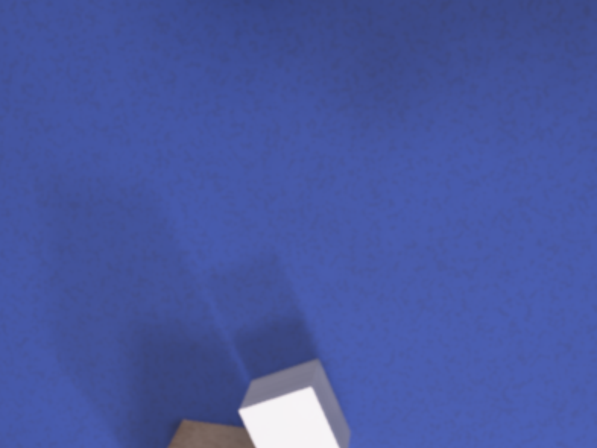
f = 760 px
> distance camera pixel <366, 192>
Approx. 31.8 cm.
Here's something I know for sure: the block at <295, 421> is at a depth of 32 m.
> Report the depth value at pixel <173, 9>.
Approx. 30.9 cm.
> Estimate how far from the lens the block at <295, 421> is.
32 m can't be right. It looks like about 32.2 cm.
